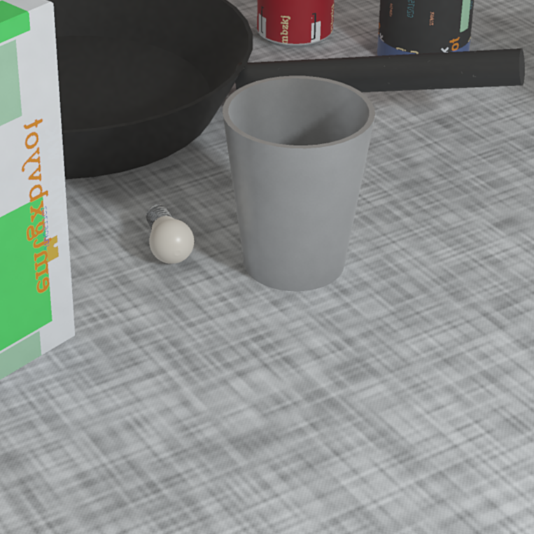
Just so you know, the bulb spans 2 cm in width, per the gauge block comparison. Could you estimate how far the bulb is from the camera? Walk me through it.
Actual size ≈ 2.0 cm (as stated)
Endpoints: (151, 250), (180, 220)
Apparent size = √((180 − 151)² + (250 − 220)²) = 42 px
Focal length ≈ 1580 px
Distance = focal length × actual size ÷ apparent size = 1580 × 2.0 ÷ 42 = 75.2 cm
